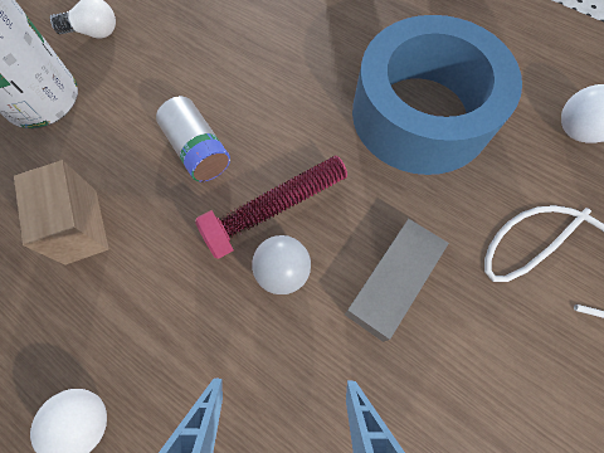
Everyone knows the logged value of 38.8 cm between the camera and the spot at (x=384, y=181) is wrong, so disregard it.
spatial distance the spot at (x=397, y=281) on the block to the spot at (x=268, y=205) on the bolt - 10.1 cm
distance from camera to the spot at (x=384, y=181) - 30.6 cm
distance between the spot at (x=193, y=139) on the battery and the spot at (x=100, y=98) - 12.2 cm
